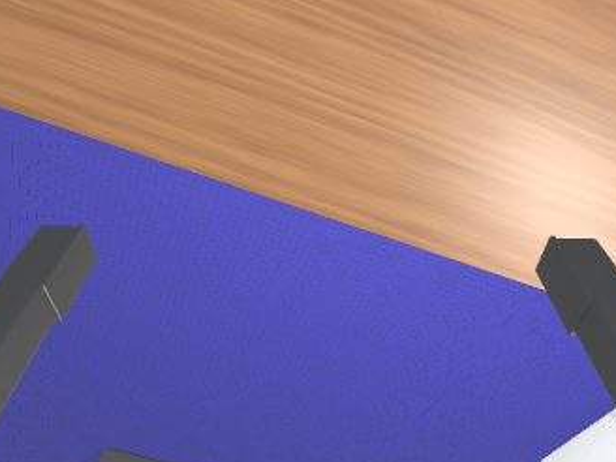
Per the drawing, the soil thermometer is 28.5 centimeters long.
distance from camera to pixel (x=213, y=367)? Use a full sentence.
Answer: Measured from the camera, pixel (x=213, y=367) is 139.8 centimeters away.
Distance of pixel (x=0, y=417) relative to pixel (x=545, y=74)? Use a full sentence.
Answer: The 3D distance between pixel (x=545, y=74) and pixel (x=0, y=417) comes to 206.8 centimeters.
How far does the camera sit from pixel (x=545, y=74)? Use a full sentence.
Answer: The depth of pixel (x=545, y=74) is 13.9 centimeters.
